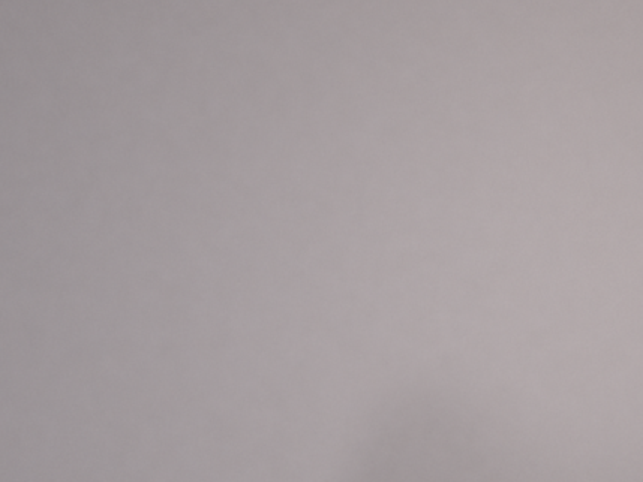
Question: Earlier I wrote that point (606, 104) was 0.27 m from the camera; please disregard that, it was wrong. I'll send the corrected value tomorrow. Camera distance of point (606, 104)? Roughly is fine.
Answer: Approximately 0.2 m.

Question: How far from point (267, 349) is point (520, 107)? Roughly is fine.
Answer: Approximately 0.07 m.

